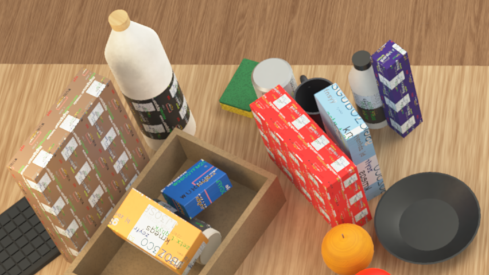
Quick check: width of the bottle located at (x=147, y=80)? Approximately 0.09 m
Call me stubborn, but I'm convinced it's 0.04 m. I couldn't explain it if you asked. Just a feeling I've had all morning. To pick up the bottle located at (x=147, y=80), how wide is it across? Approximately 0.09 m
